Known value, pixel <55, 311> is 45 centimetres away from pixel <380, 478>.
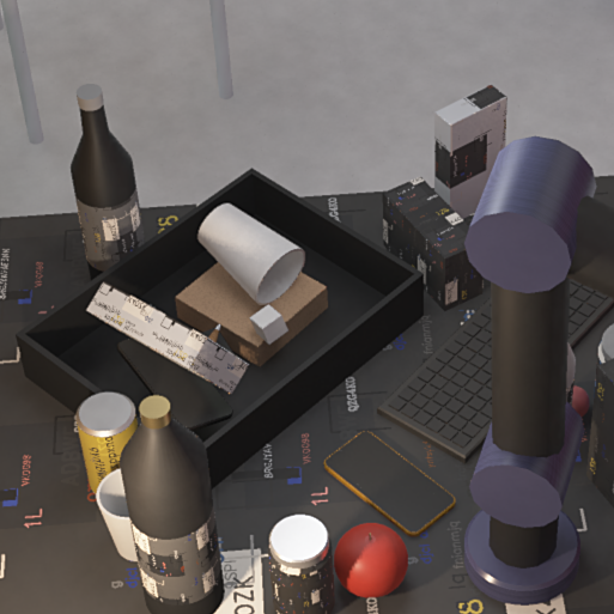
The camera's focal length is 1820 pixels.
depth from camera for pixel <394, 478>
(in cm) The camera is 211 centimetres from pixel <394, 478>.
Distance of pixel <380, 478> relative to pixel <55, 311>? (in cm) Based on your figure, 45 centimetres.
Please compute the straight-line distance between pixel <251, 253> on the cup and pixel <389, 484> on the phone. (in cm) 34 centimetres
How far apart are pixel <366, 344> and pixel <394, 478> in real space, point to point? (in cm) 19 centimetres
